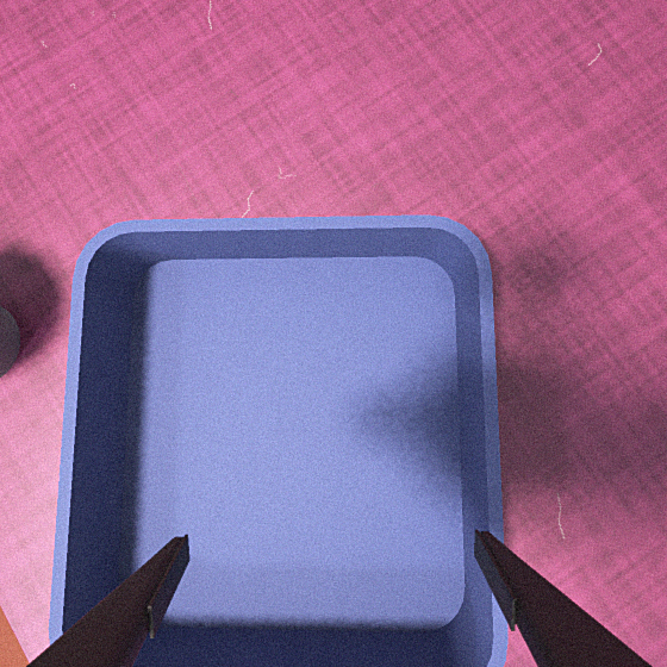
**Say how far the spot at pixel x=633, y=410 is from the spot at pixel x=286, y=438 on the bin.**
20.7 cm.

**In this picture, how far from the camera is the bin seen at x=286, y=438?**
26.5 cm.

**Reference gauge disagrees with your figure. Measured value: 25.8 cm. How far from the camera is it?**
25.8 cm.

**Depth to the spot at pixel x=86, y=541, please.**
22.2 cm.

